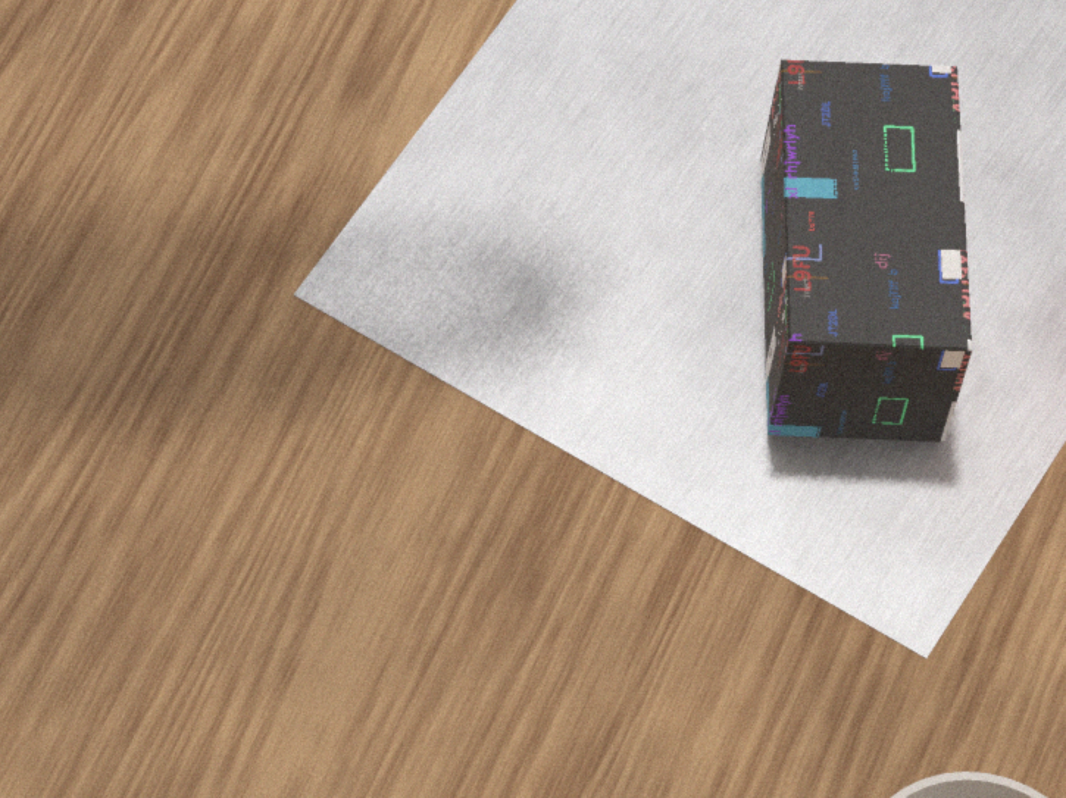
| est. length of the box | 0.14 meters |
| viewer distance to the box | 1.66 meters |
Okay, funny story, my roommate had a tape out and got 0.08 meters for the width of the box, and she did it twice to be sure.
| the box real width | 0.08 meters |
